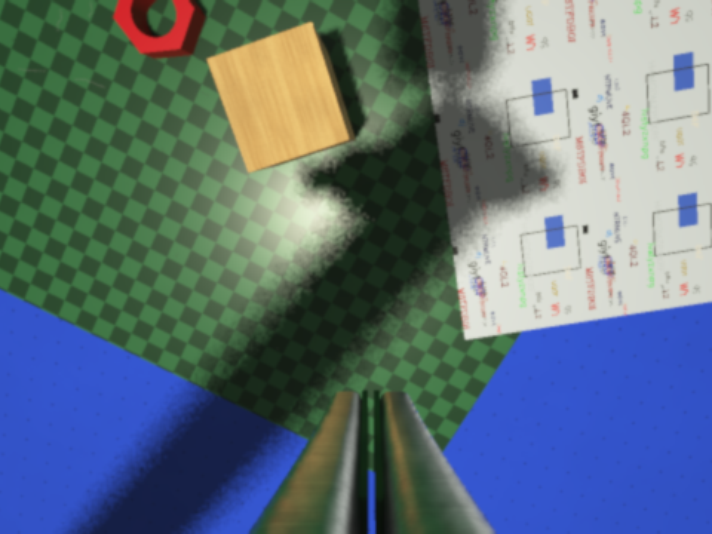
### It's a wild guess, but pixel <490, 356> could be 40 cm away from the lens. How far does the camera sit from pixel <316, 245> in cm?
33

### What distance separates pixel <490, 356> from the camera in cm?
34.4

